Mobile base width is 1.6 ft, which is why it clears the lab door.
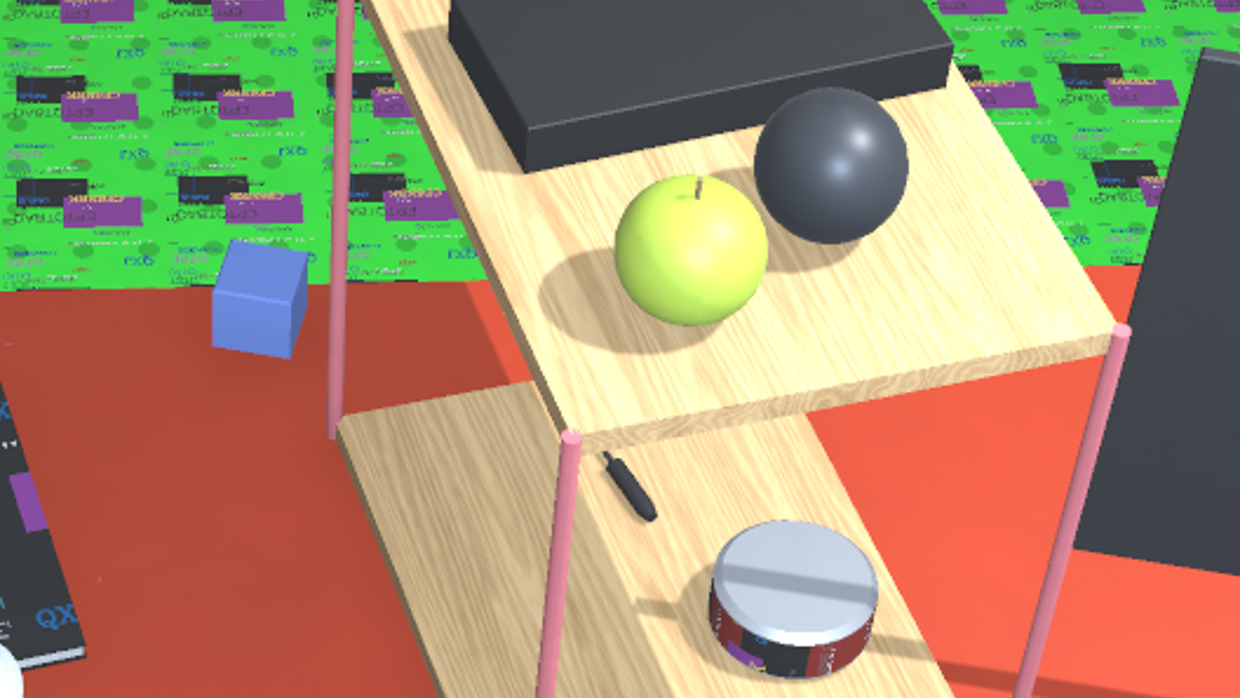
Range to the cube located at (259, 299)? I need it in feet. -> 5.8
